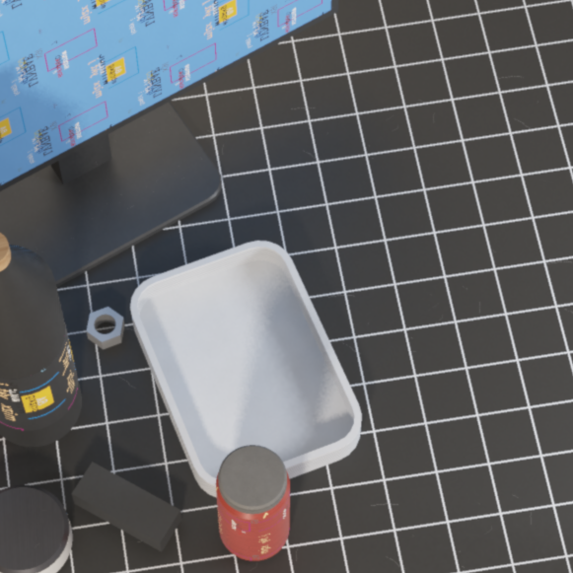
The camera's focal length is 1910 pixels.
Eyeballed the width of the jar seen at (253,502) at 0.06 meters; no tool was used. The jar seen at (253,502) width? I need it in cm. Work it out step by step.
Distance from the camera ≈ 159.2 cm
Opposite edges: (217, 502), (289, 502)
Size in the image = 289 − 217 = 72 px
Actual size = distance from the camera × size in the image / focal length = 159.2 × 72 / 1910 = 6.0 cm
